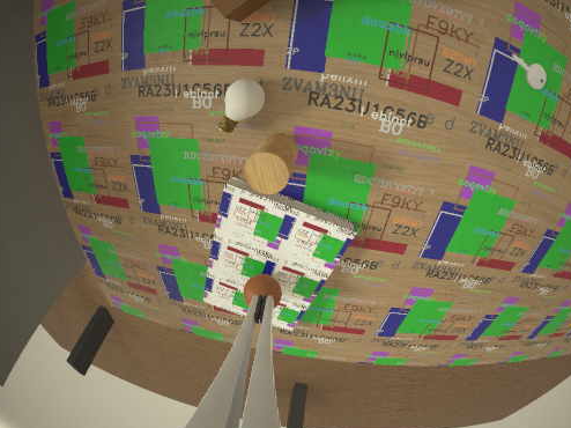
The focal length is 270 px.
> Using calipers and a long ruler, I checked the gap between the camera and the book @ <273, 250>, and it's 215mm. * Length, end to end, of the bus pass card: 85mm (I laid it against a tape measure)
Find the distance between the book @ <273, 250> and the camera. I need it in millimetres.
215
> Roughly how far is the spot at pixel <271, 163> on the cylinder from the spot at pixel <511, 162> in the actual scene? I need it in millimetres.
175
